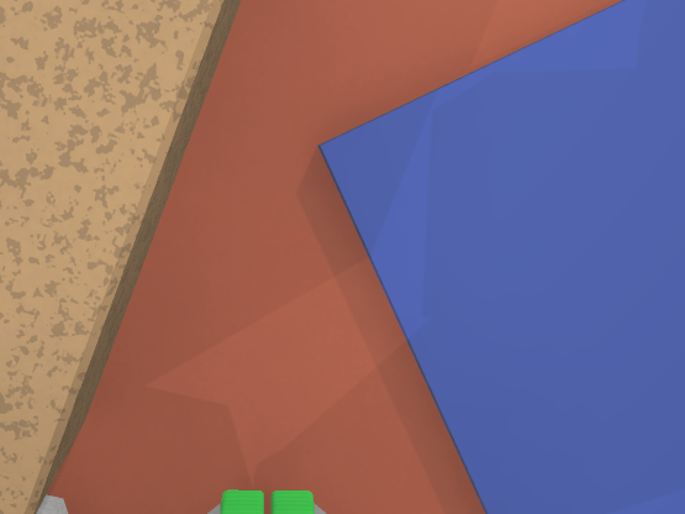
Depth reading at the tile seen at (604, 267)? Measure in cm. 10.9 cm
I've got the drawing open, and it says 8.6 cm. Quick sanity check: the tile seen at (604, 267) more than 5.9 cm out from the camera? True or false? true
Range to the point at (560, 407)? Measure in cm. 8.8 cm
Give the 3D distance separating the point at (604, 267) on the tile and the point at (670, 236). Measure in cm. 0.7 cm
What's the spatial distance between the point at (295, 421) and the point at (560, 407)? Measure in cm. 2.7 cm
